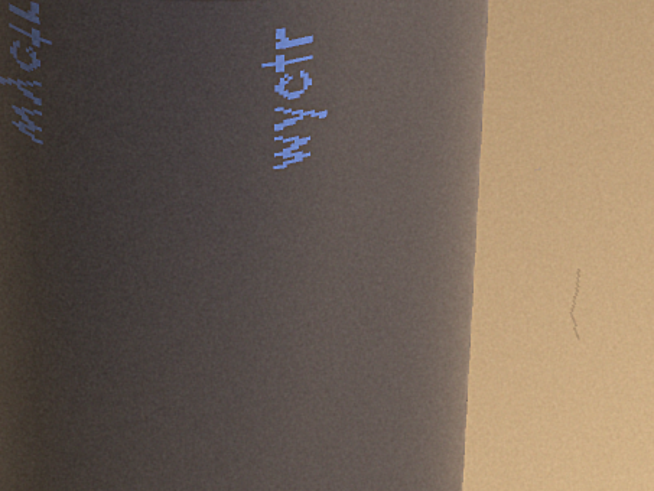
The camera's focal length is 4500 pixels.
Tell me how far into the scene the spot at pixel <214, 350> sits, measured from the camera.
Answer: 41.3 centimeters
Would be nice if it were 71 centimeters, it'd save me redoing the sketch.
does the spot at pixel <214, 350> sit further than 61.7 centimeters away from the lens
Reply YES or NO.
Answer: NO
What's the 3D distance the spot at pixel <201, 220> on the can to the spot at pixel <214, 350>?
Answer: 1.5 centimeters
